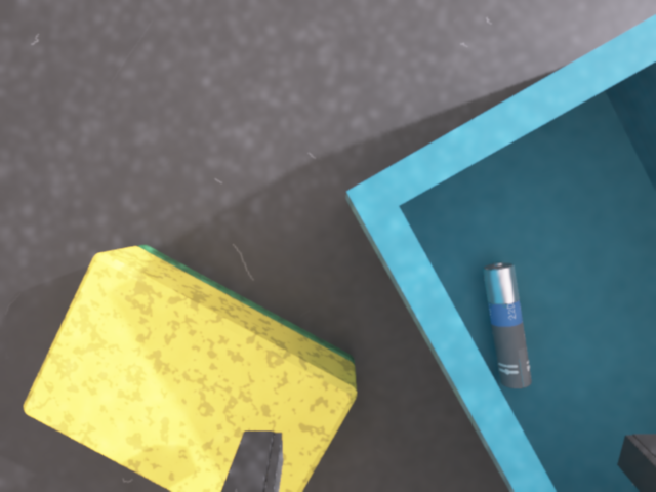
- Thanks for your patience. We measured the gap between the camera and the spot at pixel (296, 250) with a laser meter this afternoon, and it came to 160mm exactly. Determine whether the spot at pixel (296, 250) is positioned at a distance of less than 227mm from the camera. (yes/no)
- yes
